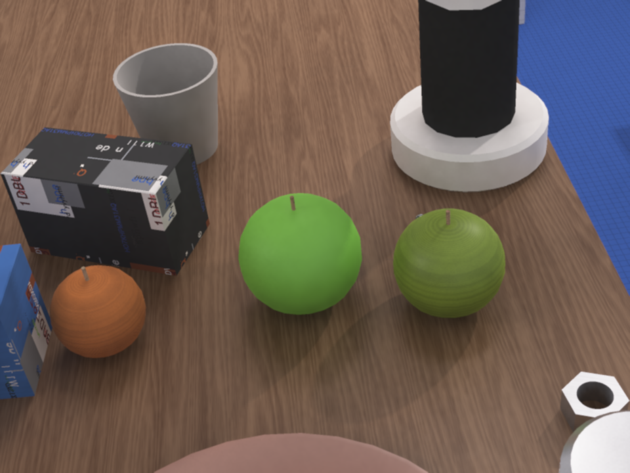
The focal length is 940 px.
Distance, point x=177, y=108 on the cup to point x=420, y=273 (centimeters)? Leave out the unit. 26.1
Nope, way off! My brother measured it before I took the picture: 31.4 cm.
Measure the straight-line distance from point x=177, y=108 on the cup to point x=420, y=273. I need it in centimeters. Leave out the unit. 31.4
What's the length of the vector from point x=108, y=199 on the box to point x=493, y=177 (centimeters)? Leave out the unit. 33.9
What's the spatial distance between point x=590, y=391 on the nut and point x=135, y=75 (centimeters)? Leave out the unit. 53.9
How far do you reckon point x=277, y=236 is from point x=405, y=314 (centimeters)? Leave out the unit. 12.5
